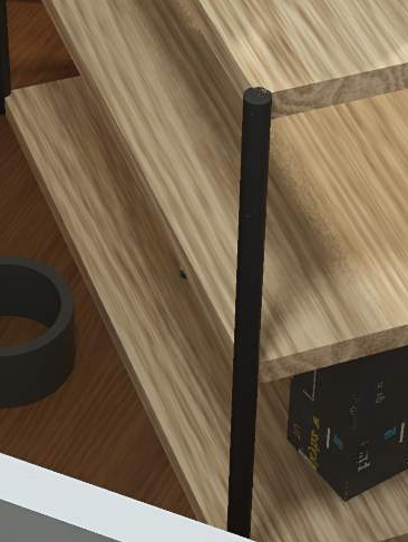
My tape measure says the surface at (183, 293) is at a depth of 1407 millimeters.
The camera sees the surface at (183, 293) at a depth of 1407 millimeters.
